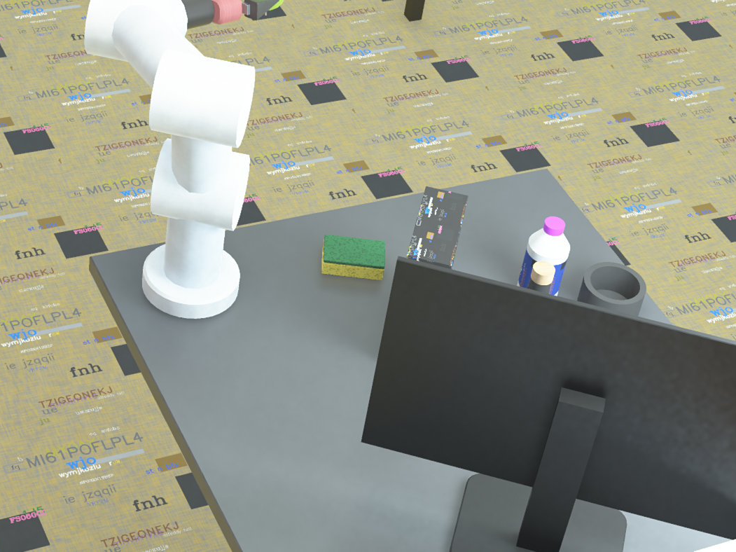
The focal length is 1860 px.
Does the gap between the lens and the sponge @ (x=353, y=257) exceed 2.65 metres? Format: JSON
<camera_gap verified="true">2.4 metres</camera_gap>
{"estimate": false}

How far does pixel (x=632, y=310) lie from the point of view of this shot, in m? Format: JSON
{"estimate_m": 2.39}

